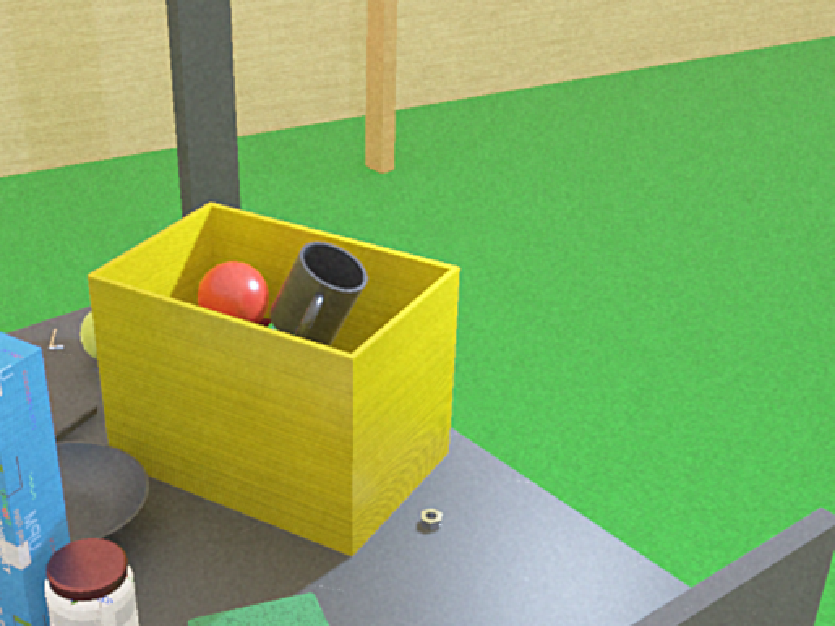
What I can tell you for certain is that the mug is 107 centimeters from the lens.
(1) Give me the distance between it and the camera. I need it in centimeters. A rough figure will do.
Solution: 107 centimeters
